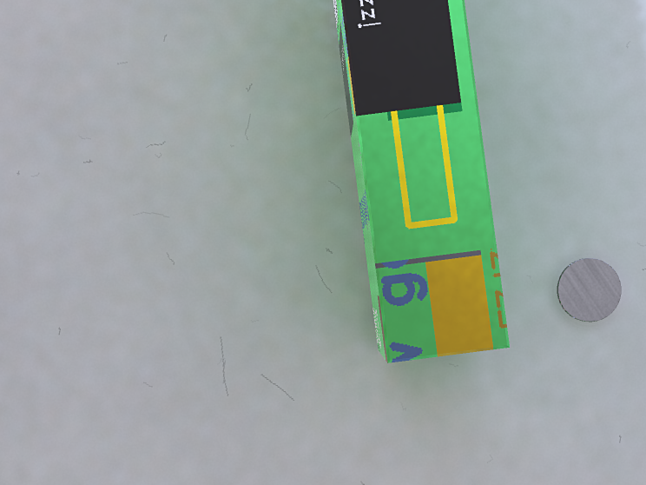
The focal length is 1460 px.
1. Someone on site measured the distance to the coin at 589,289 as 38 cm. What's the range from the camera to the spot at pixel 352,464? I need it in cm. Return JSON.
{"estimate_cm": 38}
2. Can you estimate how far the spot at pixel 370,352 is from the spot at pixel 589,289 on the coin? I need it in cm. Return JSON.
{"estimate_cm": 5.9}
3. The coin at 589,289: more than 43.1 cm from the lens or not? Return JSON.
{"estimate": false}
